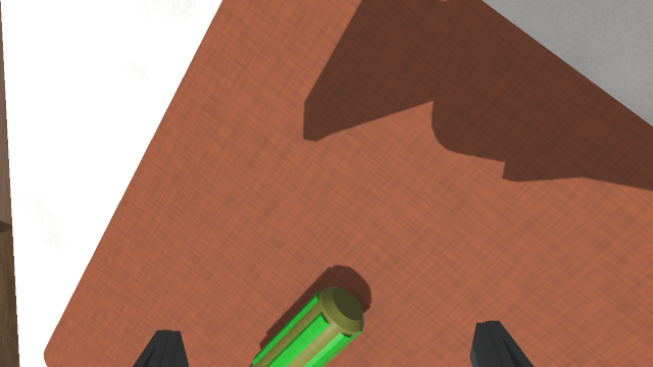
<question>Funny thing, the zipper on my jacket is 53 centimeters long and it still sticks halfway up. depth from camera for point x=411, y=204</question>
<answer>17.4 centimeters.</answer>
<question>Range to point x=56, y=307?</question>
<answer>25.2 centimeters.</answer>
